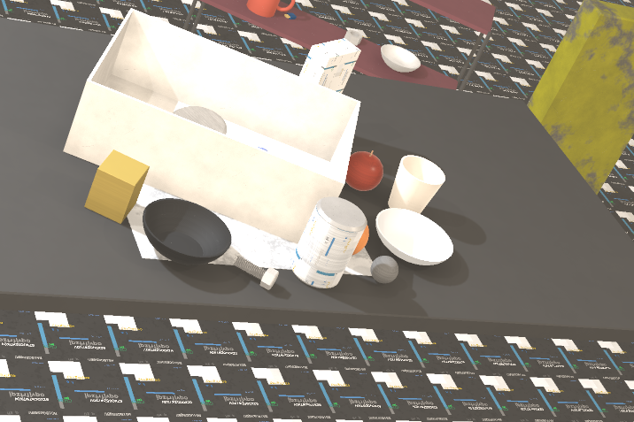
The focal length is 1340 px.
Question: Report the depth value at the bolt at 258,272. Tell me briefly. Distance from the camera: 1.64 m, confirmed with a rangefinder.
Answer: 1.64 m.

